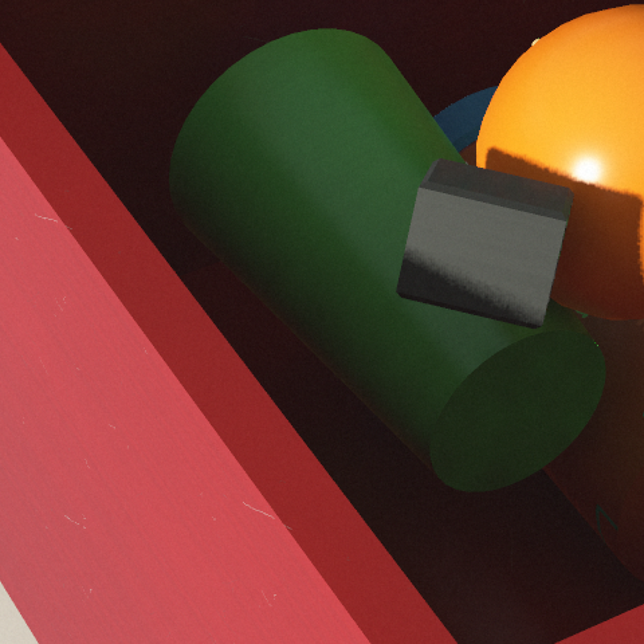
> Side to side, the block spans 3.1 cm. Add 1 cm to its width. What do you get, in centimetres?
4.1 cm
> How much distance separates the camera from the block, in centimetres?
55.2 cm
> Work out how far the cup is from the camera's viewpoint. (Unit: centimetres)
62.7 cm
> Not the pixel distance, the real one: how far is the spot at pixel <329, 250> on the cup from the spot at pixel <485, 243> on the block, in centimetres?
8.1 cm
